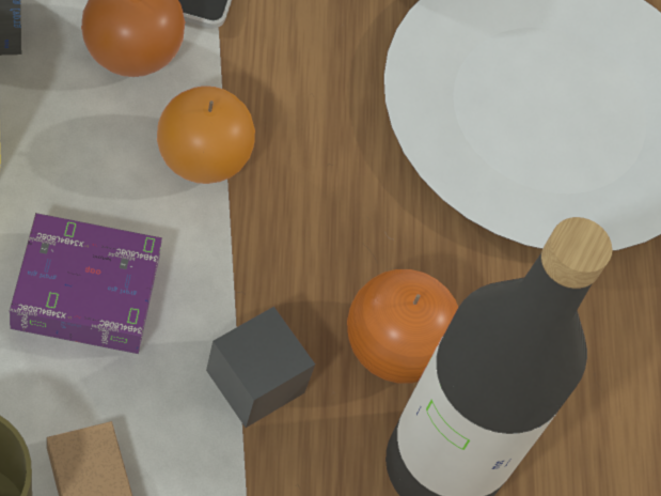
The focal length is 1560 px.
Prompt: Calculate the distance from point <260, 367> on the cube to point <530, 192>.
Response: 26 cm

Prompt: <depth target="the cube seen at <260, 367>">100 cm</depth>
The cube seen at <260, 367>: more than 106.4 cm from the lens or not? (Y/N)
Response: N

